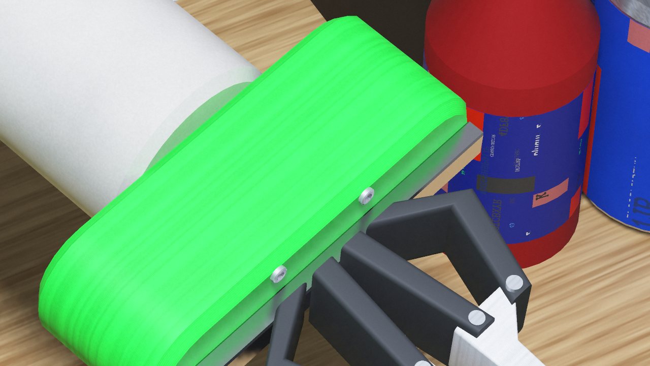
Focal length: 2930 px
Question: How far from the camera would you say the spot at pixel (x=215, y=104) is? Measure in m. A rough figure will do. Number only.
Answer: 0.79

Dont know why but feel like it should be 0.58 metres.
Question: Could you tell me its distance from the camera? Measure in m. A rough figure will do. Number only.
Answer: 0.79

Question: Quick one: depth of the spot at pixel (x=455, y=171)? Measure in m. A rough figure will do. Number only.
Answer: 0.81

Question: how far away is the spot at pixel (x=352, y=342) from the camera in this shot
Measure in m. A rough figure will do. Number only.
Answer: 0.77

